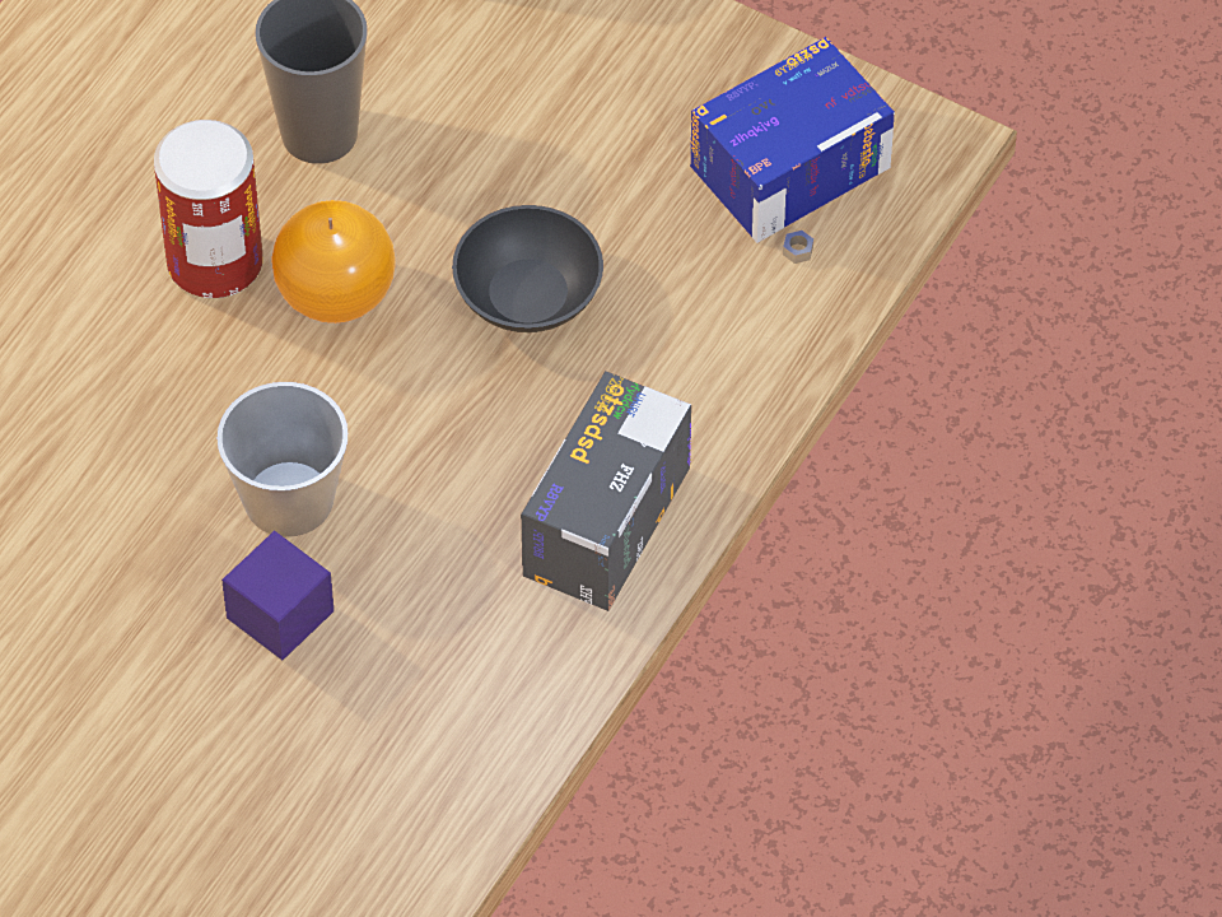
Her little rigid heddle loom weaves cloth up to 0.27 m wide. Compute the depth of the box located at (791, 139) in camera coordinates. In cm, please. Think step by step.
Physical size ≈ 13.2 cm
Opposite edges: (708, 185), (875, 91)
Apparent size = √((875 - 708)² + (185 - 91)²) = 192 px
Focal length ≈ 4910 px
Distance = focal length × physical size / apparent size = 4910 × 13.2 / 192 = 337.6 cm
